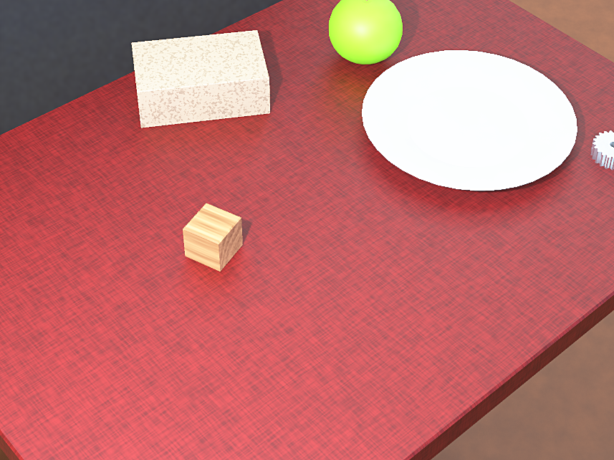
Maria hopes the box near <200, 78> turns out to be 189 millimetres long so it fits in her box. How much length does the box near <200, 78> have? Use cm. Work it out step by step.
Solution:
Depth ≈ 115.7 cm
Edges: (136, 85), (266, 70)
Span in the image = √((266 − 136)² + (85 − 70)²) = 131 px
Focal length ≈ 1180 px
Physical span = depth × span in the image ÷ focal length = 115.7 × 131 ÷ 1180 = 12.8 cm
